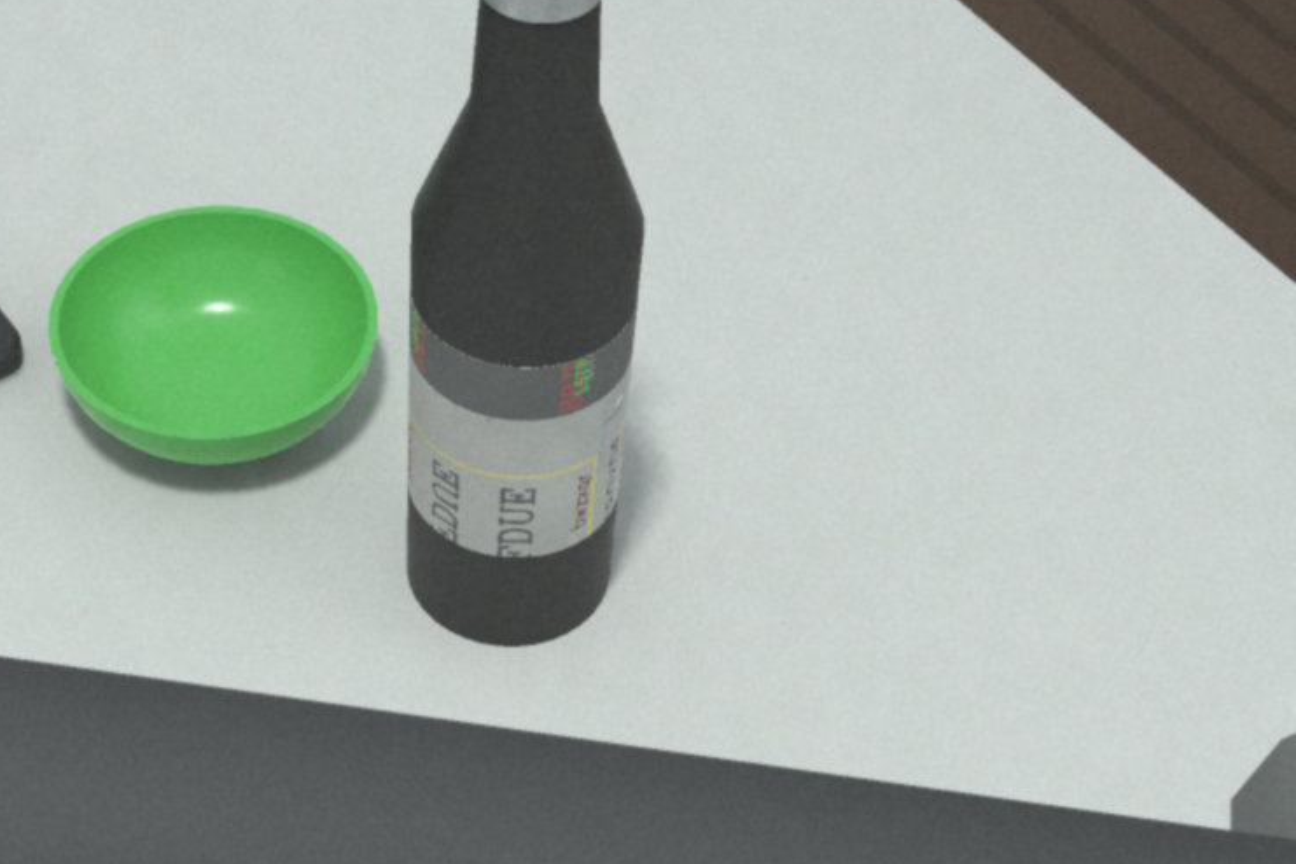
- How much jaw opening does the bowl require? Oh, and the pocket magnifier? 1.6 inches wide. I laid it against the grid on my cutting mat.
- Probably around 3.9 inches.
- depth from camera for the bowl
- About 33.8 inches.
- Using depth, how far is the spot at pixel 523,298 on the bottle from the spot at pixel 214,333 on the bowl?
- It's about 8 inches.
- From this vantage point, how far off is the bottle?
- 26.6 inches from the camera.
